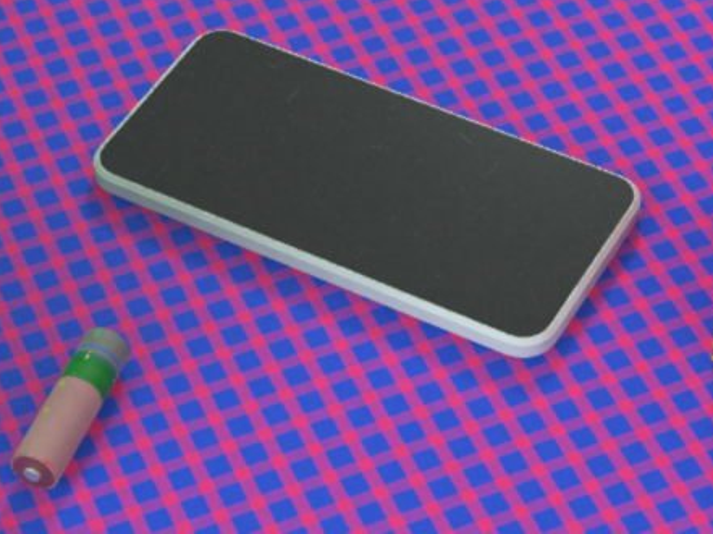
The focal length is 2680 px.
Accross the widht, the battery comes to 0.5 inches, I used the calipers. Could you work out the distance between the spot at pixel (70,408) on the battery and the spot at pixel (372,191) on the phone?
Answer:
4.5 inches
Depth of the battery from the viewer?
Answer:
27.5 inches
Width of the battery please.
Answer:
0.5 inches
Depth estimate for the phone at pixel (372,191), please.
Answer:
29.9 inches
